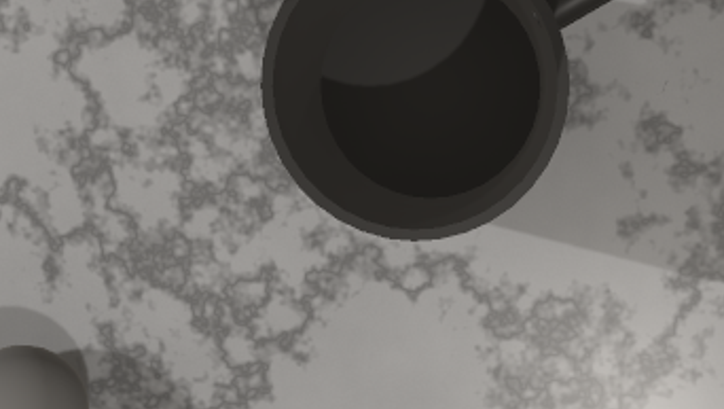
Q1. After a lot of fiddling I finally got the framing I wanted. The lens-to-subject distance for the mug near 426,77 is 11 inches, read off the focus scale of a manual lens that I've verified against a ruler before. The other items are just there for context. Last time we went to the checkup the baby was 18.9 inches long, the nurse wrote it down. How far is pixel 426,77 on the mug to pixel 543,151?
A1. 2.8 inches

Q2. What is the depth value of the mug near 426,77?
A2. 11 inches

